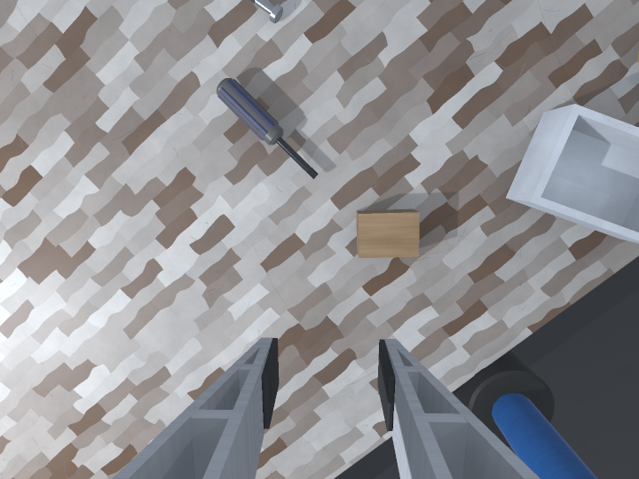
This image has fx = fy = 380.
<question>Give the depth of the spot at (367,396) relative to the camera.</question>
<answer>42 cm</answer>
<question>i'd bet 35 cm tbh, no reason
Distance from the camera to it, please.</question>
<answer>42 cm</answer>
